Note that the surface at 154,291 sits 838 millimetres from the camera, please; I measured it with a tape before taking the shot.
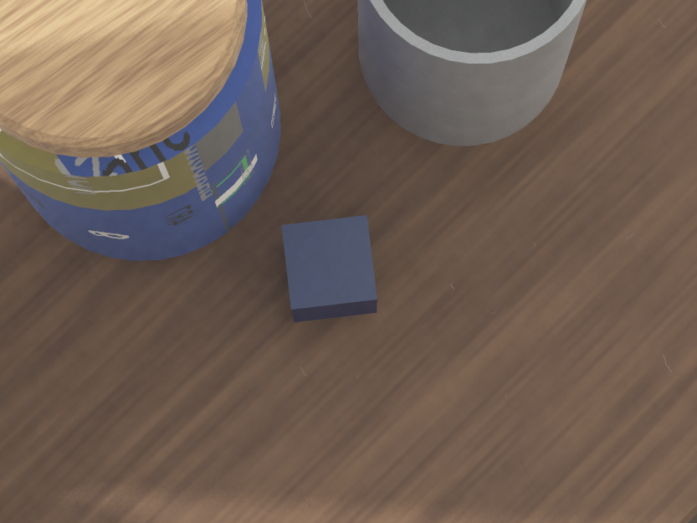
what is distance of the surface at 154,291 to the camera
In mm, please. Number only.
838
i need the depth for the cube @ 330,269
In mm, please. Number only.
807
